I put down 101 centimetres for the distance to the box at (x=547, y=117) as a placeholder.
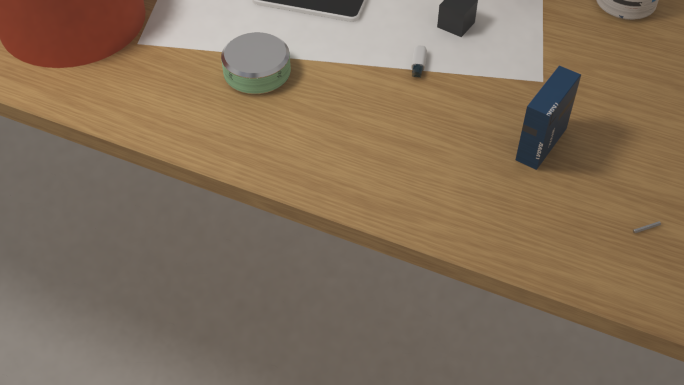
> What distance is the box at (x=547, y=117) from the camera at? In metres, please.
approximately 0.936 meters
